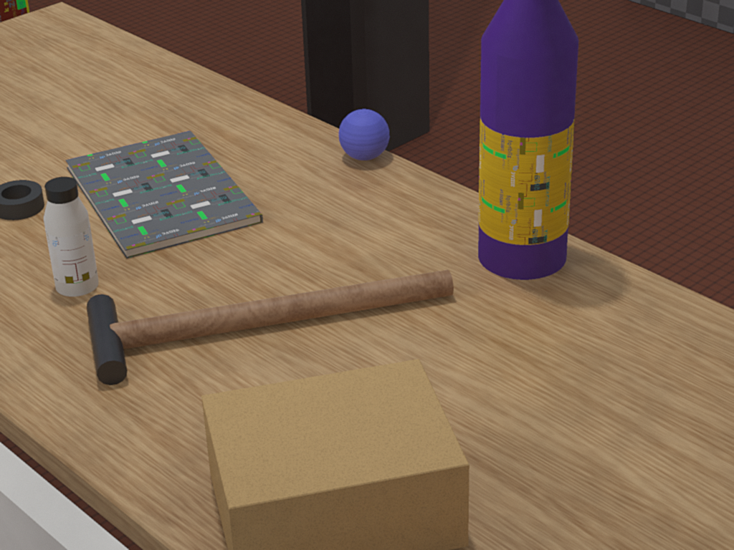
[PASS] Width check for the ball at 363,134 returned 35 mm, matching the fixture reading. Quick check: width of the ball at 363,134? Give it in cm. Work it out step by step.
Physical size = 3.5 cm (given)
No estimate is needed, so the answer is 3.5 cm.
